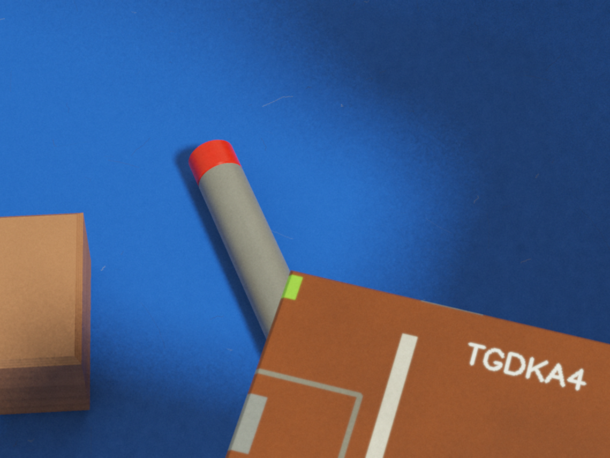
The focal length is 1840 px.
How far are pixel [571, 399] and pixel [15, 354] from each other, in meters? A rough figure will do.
0.22 m
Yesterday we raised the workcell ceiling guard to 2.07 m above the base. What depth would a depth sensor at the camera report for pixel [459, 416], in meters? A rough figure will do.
0.39 m
